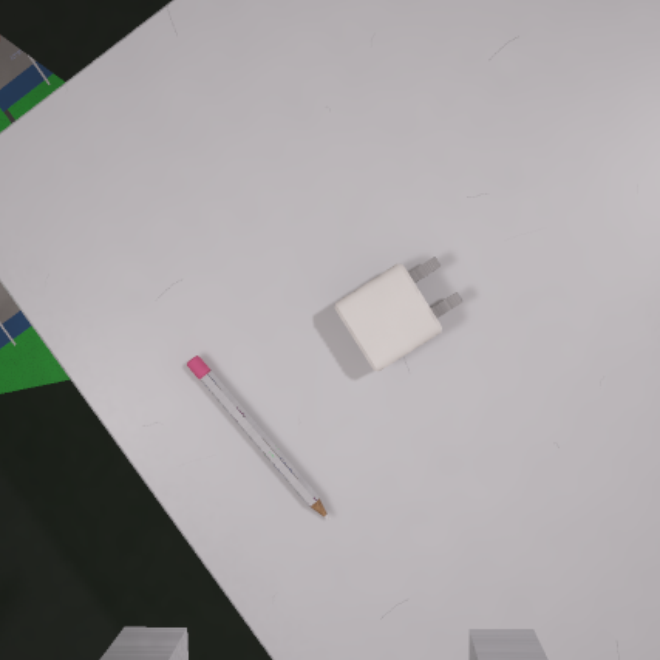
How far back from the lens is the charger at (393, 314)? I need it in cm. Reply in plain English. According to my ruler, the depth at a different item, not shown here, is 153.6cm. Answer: The charger at (393, 314) is at a depth of 32cm.
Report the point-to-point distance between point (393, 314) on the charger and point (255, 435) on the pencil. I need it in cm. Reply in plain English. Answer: Straight-line distance, point (393, 314) on the charger to point (255, 435) on the pencil: 10.2cm.
